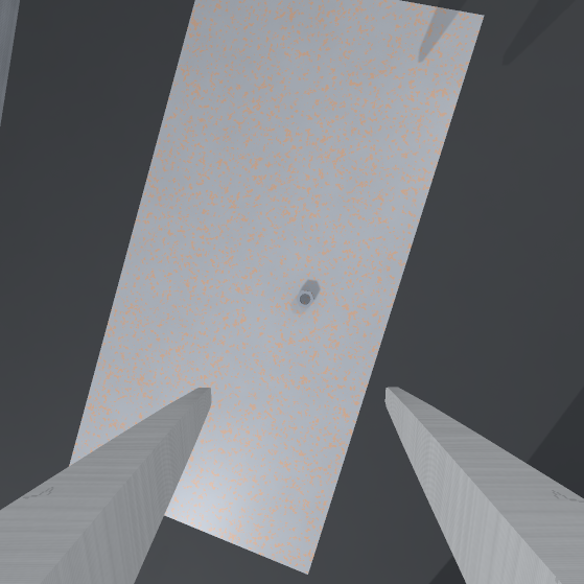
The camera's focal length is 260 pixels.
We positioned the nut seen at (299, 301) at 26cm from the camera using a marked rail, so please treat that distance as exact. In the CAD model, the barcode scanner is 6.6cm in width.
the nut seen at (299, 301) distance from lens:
26cm
